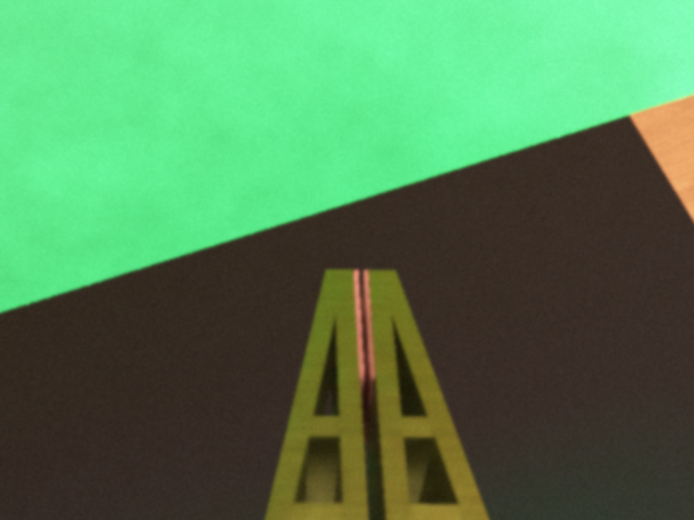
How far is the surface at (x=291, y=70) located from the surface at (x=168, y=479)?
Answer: 0.407 m
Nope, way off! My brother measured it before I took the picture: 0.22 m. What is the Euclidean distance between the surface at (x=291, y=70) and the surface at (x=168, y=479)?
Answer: 0.22 m
